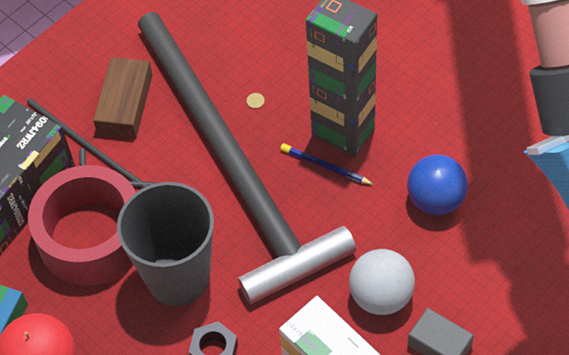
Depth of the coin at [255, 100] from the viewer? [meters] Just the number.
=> 1.37
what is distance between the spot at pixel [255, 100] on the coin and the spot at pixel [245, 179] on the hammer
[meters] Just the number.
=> 0.11
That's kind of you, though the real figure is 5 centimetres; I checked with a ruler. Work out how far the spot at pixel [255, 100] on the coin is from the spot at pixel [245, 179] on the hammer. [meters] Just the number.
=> 0.05
